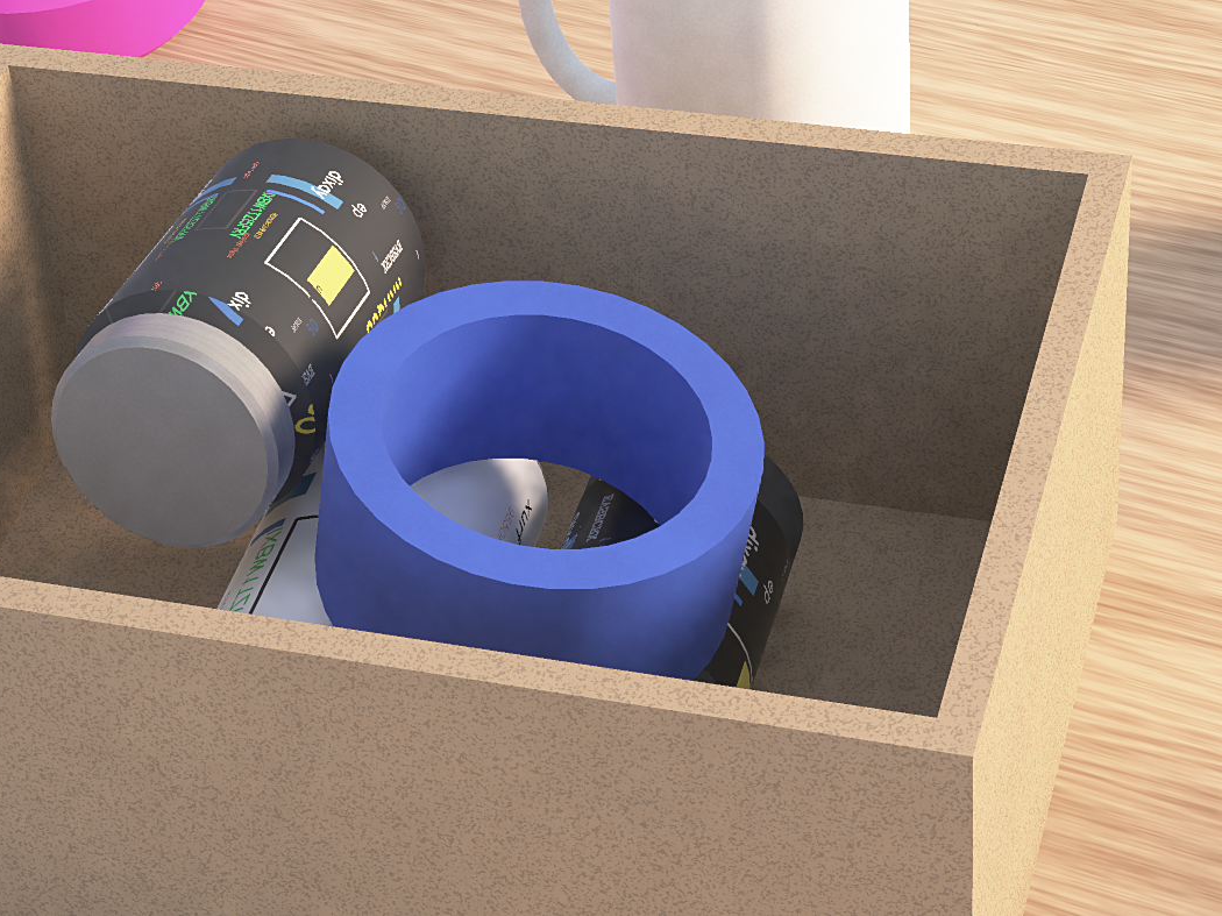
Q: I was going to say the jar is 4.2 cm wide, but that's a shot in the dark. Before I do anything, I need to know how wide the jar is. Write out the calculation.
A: Distance from the camera ≈ 79.9 cm
Edge pixels: (142, 261), (327, 415)
Span in pixels = √((327 − 142)² + (415 − 261)²) = 241 px
Focal length ≈ 3360 px
Physical span = distance from the camera × span in pixels ÷ focal length = 79.9 × 241 ÷ 3360 = 5.7 cm
